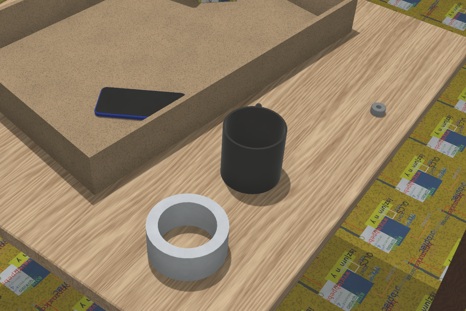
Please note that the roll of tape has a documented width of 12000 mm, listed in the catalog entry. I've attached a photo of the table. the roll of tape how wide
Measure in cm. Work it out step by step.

12000 mm can't be right, so I'll go by the picture.
Depth ≈ 84.7 cm
Edges: (146, 237), (228, 237)
Span in pixels = 228 - 146 = 82 px
Focal length ≈ 670 px
True span = depth · span in pixels / focal length = 84.7 · 82 / 670 = 10.4 cm
